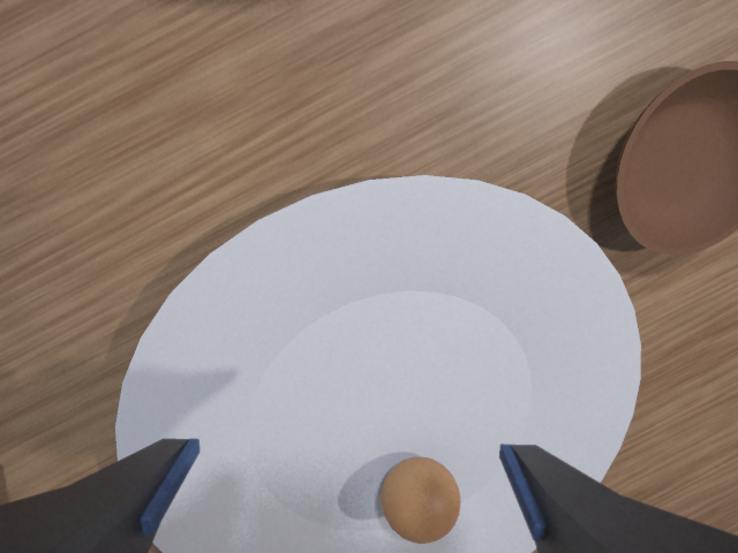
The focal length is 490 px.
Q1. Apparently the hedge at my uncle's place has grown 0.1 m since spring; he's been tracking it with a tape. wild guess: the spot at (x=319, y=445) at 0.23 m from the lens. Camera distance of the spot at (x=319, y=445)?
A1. 0.24 m.

